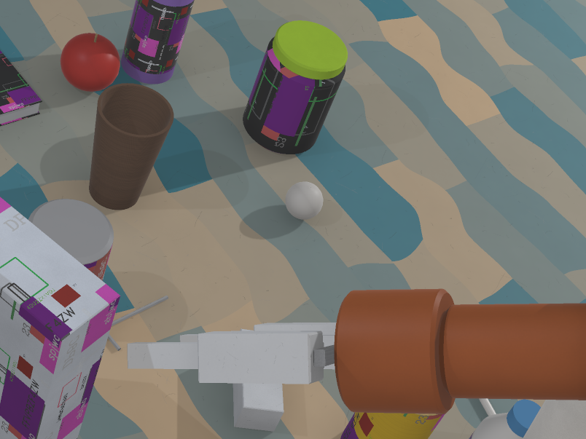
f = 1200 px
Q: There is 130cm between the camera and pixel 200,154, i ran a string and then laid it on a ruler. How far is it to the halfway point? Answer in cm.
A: 65
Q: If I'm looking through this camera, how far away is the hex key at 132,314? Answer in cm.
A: 112.5
